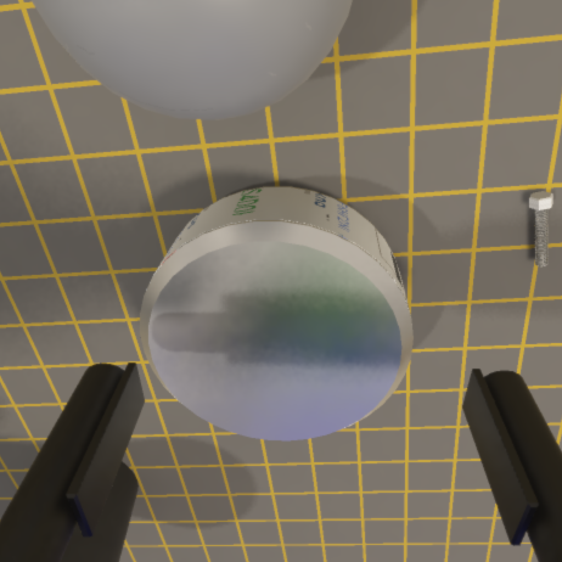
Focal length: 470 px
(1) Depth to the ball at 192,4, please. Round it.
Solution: 7cm
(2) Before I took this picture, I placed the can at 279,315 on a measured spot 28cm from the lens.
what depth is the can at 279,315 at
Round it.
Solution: 28cm
